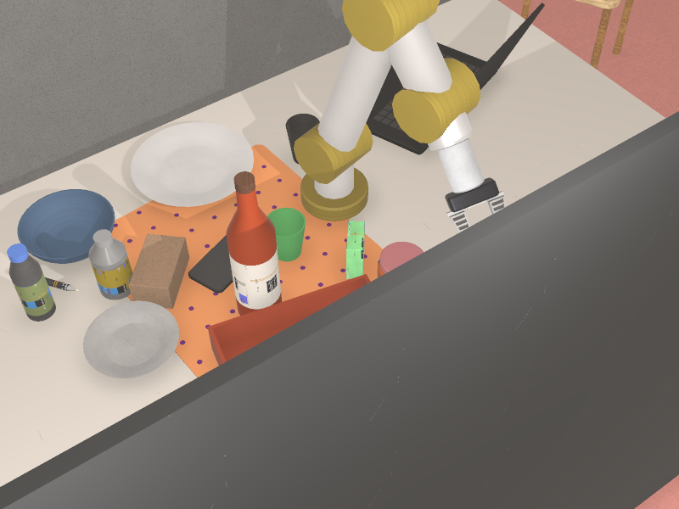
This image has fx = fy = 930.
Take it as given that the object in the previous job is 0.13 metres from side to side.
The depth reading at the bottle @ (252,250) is 1.41 metres.
